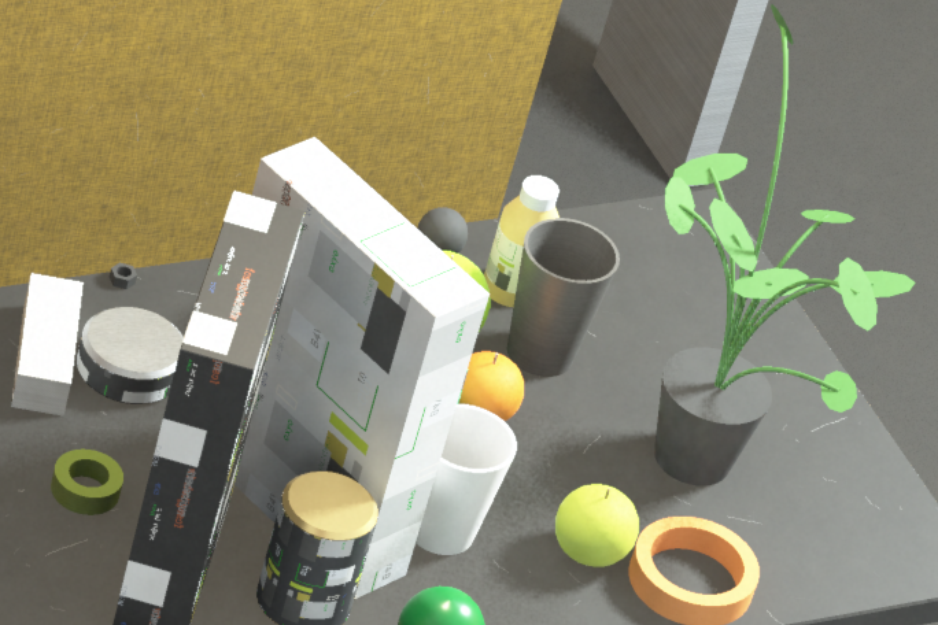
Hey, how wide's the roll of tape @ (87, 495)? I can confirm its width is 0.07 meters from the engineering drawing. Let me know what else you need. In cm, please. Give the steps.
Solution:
Actual size = 7.0 cm, as given
Answer: 7.0 cm
